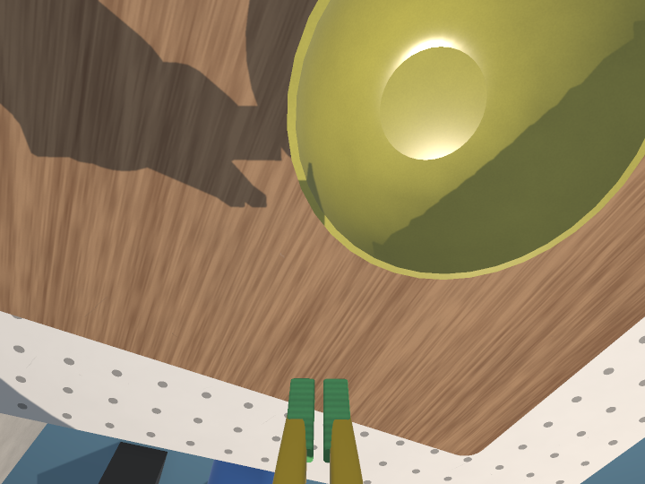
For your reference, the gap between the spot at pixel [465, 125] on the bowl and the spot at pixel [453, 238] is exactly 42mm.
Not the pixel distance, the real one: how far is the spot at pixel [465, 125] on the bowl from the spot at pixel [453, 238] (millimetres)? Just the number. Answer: 42
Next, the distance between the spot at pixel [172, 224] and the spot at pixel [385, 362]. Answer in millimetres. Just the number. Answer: 131
